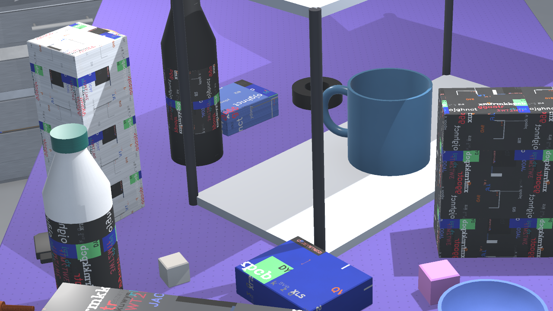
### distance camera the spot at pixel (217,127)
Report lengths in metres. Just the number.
1.176

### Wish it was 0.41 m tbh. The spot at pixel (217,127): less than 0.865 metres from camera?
Nope

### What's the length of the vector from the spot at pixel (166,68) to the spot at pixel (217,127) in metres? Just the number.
0.09

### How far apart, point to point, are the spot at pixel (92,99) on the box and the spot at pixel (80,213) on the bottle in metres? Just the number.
0.173

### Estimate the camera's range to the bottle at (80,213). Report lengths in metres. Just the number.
0.864

